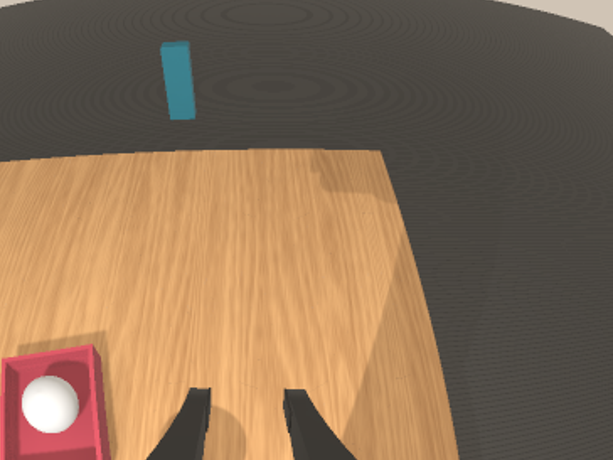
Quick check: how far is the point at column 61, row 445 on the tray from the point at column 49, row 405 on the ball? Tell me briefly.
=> Close to 6.9 cm.
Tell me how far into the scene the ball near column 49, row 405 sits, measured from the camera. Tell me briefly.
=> Maybe 38.7 cm.
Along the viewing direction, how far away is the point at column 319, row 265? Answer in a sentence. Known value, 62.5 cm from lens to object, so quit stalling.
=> It's 62.5 cm.
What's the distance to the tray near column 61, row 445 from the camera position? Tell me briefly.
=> 41.1 cm from the camera.
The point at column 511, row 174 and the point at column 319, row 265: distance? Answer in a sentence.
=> It comes to 187.4 cm.
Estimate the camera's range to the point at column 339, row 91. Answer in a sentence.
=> The camera is 249.8 cm from the point at column 339, row 91.
